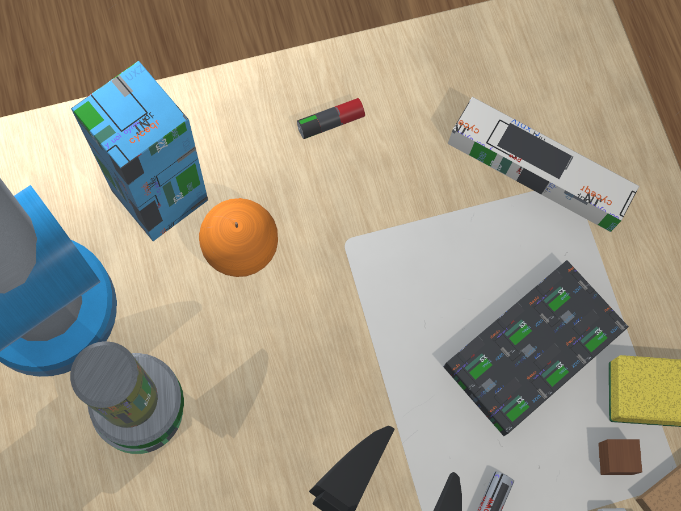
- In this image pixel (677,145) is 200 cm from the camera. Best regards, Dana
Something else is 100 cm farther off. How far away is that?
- 300 cm
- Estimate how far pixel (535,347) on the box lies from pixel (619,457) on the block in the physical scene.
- 13.8 cm
